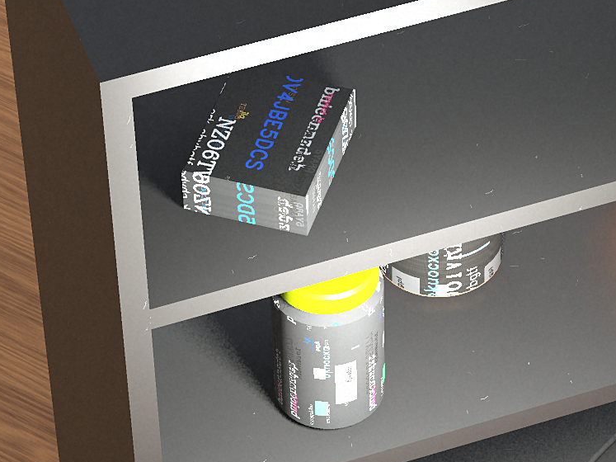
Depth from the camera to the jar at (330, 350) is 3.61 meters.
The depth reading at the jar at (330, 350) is 3.61 meters.
